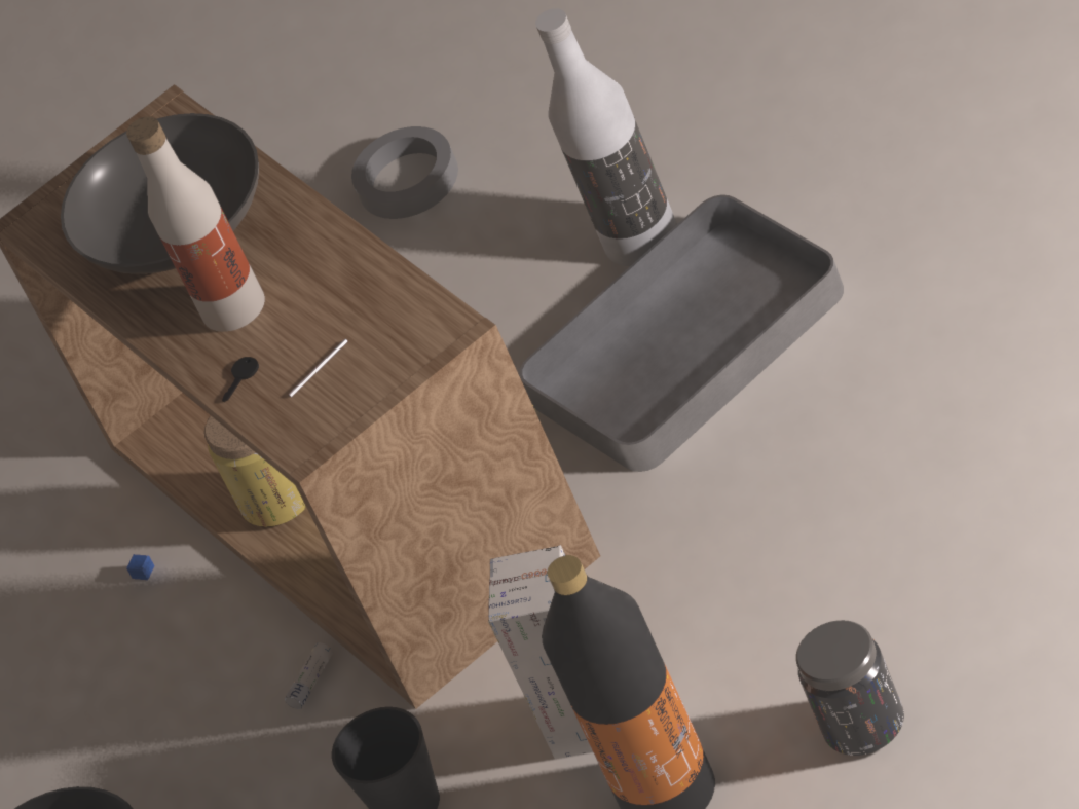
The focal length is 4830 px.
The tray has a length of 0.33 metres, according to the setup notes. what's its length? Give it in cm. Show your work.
True size ≈ 33.0 cm, as given
Answer: 33.0 cm
